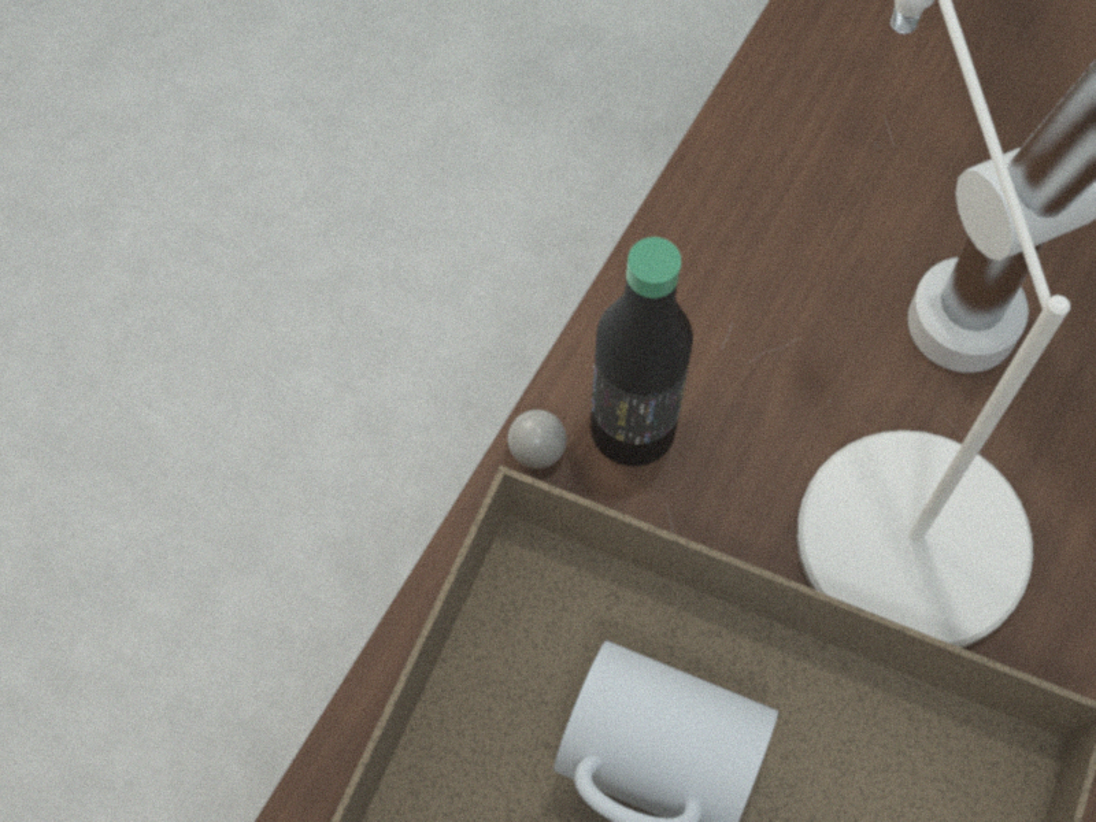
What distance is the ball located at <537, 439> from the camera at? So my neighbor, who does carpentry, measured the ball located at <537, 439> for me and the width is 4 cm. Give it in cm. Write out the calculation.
Real size = 4.0 cm, as given
Opposite edges: (508, 439), (566, 439)
Size in the image = 566 − 508 = 58 px
Focal length ≈ 1590 px
Depth = focal length × real size / size in the image = 1590 × 4.0 / 58 = 109.7 cm
